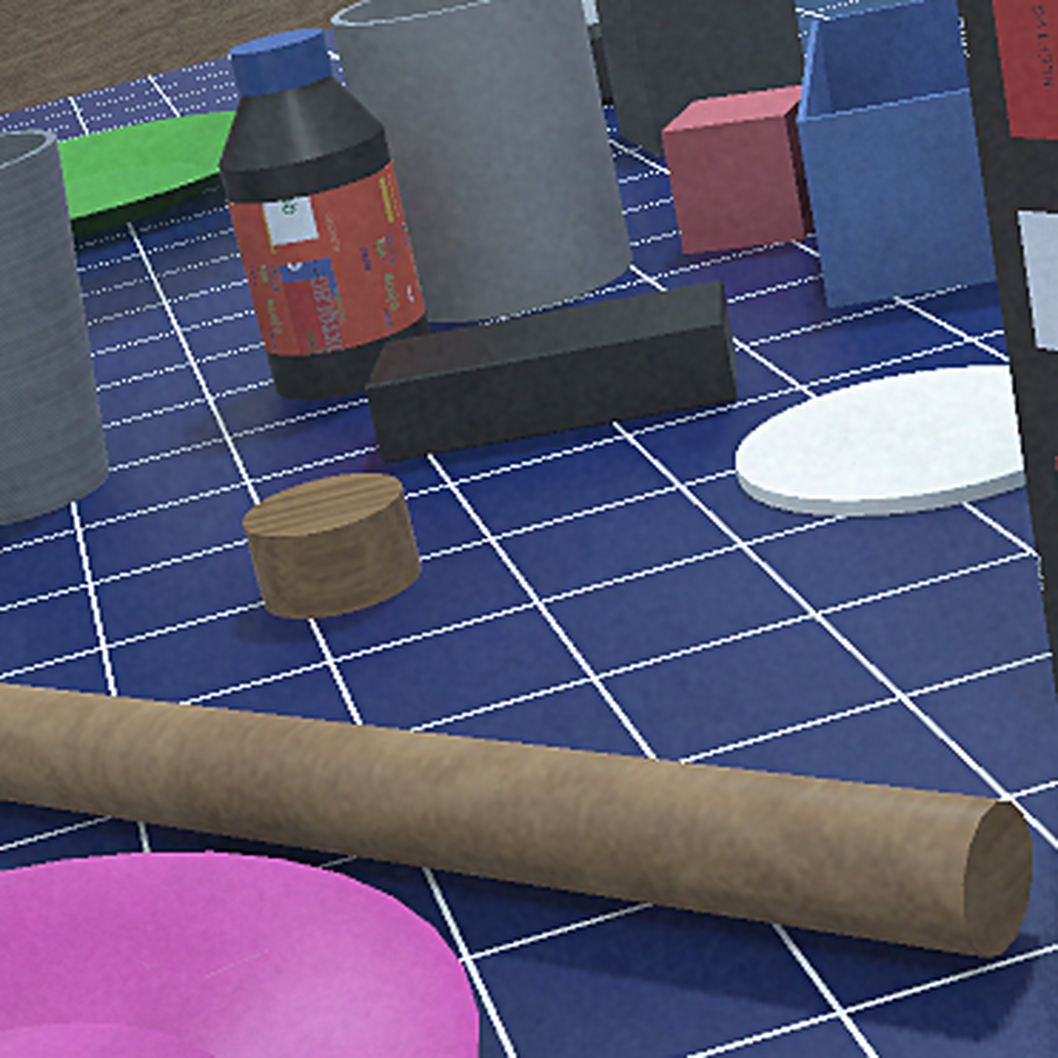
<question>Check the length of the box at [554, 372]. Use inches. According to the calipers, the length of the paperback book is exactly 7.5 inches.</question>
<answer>4 inches</answer>
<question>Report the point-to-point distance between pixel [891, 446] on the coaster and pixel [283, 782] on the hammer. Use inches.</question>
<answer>8.4 inches</answer>
